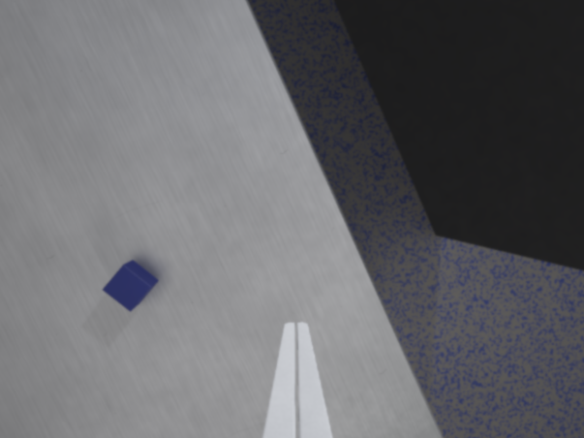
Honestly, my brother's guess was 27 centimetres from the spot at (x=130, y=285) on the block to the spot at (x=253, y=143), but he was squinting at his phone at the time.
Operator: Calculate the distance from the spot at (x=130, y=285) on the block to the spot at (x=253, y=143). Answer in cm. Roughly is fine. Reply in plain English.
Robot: Close to 15 centimetres.
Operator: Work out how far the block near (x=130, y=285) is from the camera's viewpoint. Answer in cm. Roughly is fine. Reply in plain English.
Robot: The camera is 36 centimetres from the block near (x=130, y=285).
